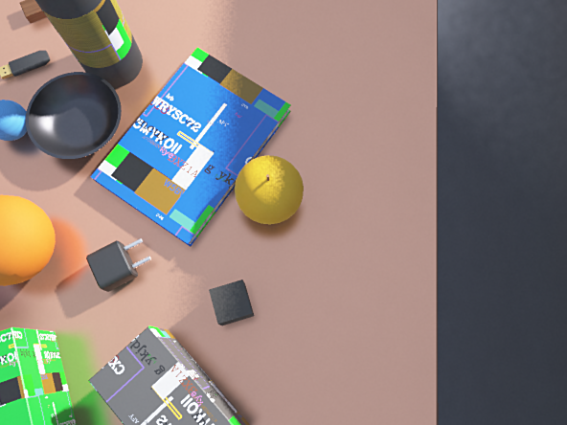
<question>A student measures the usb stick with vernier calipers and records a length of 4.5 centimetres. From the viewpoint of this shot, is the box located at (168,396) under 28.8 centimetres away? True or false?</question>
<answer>false</answer>
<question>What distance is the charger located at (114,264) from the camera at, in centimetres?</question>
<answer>46.7</answer>
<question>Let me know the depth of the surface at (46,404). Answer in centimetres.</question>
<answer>41.3</answer>
